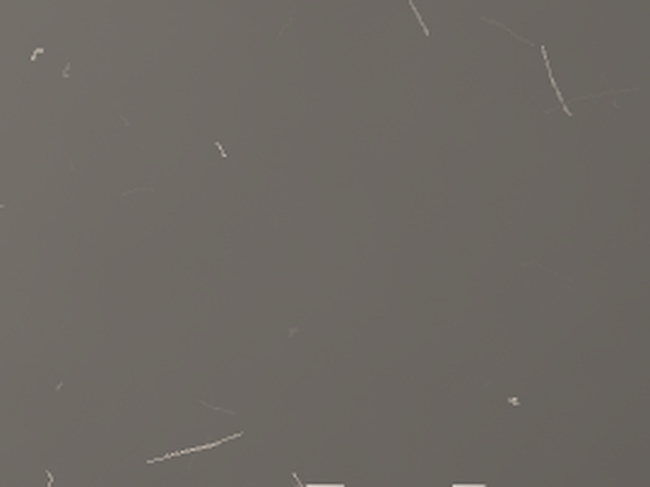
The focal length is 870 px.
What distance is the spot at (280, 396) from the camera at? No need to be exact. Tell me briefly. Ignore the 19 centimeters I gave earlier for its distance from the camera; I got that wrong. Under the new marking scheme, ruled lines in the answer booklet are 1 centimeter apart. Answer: The distance from the camera to the spot at (280, 396) is 23 centimeters.
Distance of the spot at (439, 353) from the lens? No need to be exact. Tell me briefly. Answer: The spot at (439, 353) is at a depth of 22 centimeters.
